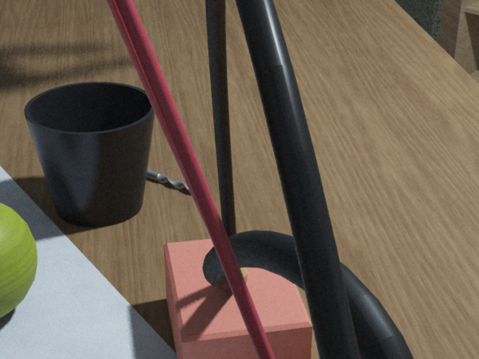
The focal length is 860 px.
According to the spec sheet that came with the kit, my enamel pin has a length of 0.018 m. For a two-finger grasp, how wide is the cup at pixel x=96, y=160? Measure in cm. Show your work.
Depth ≈ 58.2 cm
Edge pixels: (43, 170), (151, 134)
Size in the image = √((151 - 43)² + (170 - 134)²) = 114 px
Physical size = depth · size in the image / focal length = 58.2 · 114 / 860 = 7.7 cm
